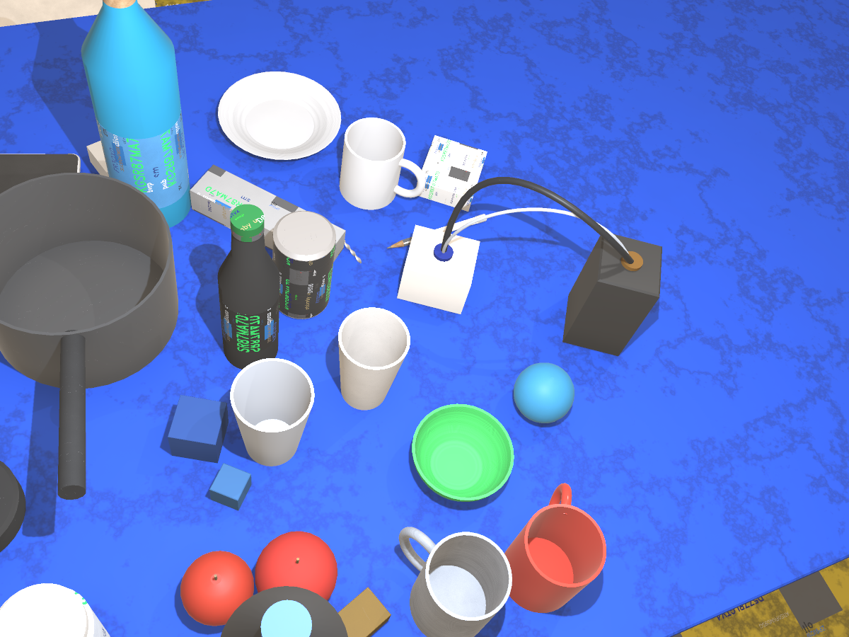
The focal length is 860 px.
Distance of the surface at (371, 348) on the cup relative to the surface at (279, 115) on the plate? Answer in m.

0.396

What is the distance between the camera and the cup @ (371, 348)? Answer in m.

0.925

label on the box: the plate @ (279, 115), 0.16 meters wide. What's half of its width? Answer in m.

0.08

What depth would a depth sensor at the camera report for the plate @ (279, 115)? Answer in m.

1.156

